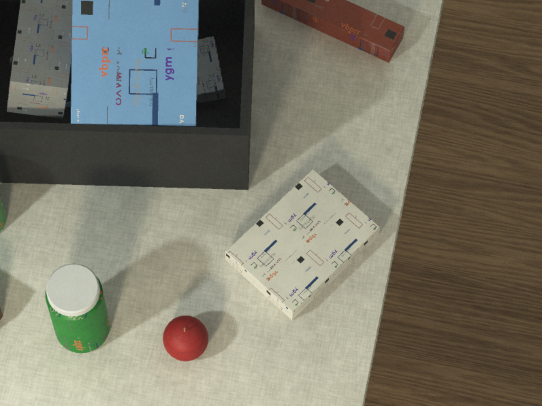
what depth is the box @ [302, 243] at 2.52 m
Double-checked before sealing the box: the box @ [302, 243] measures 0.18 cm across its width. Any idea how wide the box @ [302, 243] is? That 0.18 cm doesn't fit this picture. I'd estimate 0.18 m.
